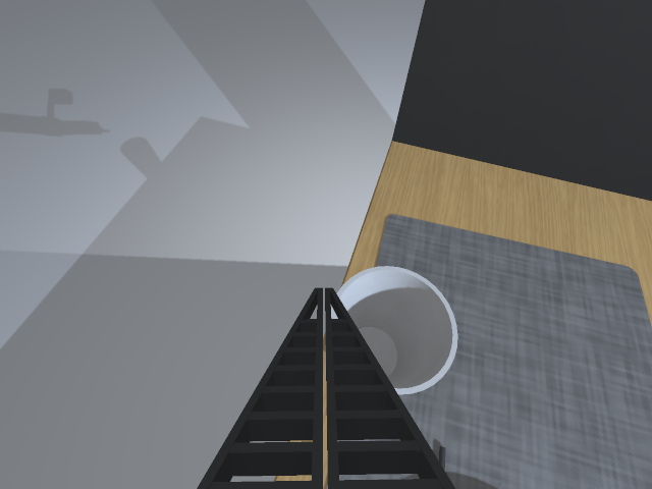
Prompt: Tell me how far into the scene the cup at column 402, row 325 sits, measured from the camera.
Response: 243mm

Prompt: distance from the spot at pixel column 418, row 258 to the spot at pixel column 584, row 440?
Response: 196mm

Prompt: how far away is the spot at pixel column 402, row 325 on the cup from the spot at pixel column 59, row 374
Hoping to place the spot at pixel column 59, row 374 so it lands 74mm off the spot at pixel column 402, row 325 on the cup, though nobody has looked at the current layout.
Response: 1223mm

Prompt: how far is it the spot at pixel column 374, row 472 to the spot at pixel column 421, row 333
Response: 161mm

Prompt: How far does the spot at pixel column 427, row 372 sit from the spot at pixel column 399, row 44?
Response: 2309mm

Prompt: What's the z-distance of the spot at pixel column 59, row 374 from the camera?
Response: 957mm

